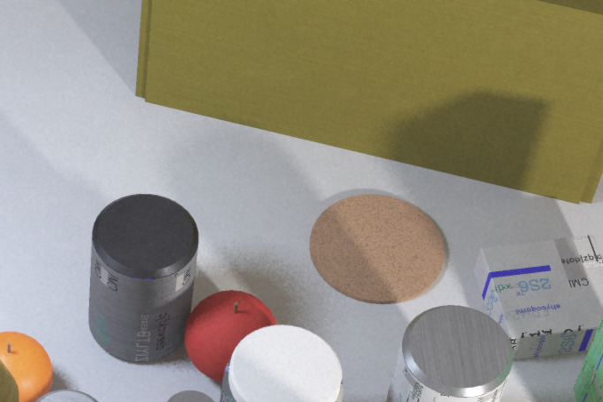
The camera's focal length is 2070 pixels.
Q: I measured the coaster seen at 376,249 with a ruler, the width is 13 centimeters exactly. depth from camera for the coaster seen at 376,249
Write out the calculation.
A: Actual size = 13.0 cm (given)
Opposite edges: (309, 249), (444, 249)
Size in pixels = 444 − 309 = 135 px
Distance = focal length × actual size ÷ size in pixels = 2070 × 13.0 ÷ 135 = 199.3 cm
